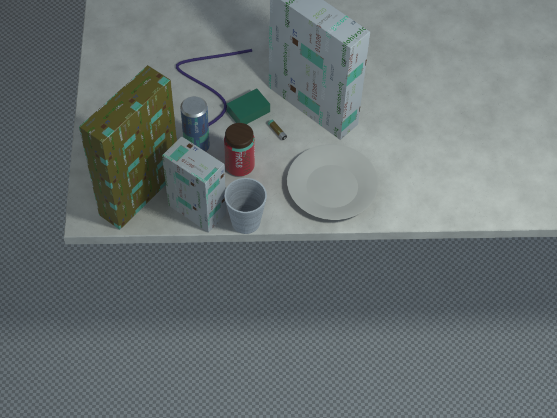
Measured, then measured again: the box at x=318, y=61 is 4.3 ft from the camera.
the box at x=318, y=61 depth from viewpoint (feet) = 4.3
